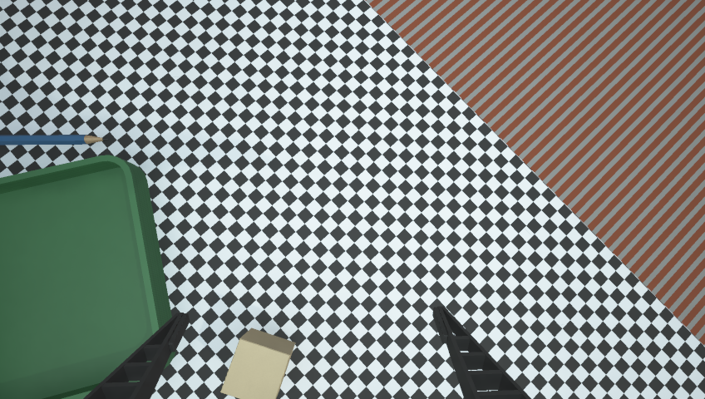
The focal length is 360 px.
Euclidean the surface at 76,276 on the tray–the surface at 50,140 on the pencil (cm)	10.4
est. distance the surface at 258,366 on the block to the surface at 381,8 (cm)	121.5
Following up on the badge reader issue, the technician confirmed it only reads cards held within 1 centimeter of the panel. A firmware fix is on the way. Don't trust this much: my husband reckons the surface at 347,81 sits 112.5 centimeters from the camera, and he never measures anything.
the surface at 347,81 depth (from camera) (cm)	29.9
